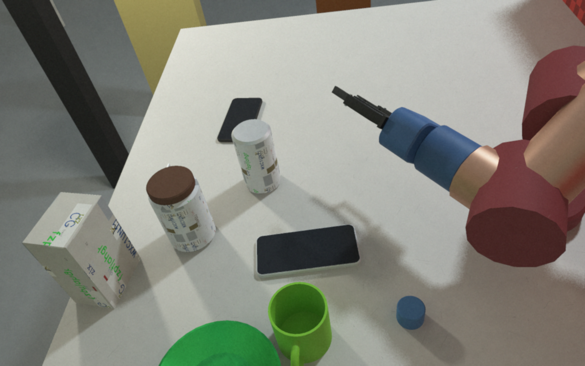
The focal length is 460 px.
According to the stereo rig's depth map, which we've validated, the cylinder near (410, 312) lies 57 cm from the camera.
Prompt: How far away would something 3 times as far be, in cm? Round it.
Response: 171 cm

